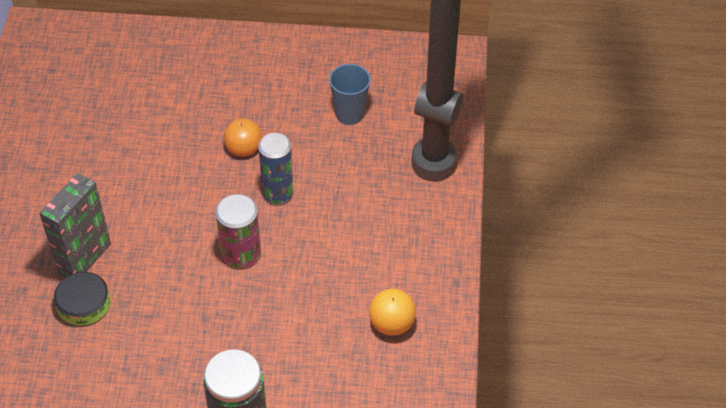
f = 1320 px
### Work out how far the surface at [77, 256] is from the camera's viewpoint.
Seen from the camera, the surface at [77, 256] lies at a depth of 2.09m.

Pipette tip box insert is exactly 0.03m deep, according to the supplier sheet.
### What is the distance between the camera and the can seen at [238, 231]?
The range from the camera to the can seen at [238, 231] is 2.06m.

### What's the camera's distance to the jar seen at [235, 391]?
The jar seen at [235, 391] sits 1.86m from the camera.

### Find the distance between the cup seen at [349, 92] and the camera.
The cup seen at [349, 92] sits 2.34m from the camera.

